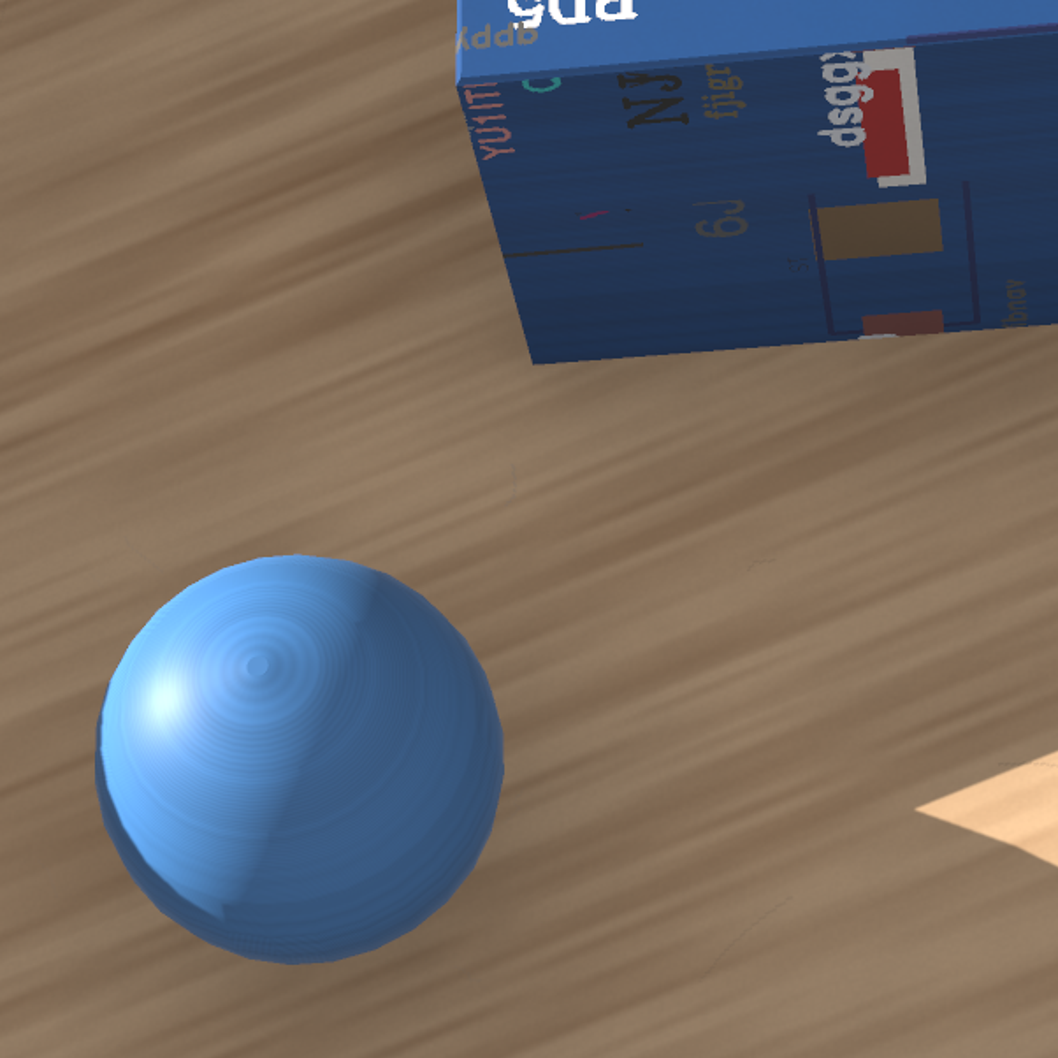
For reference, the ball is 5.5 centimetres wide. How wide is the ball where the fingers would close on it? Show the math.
Physical size ≈ 5.5 cm (given)
So the width is 5.5 cm.
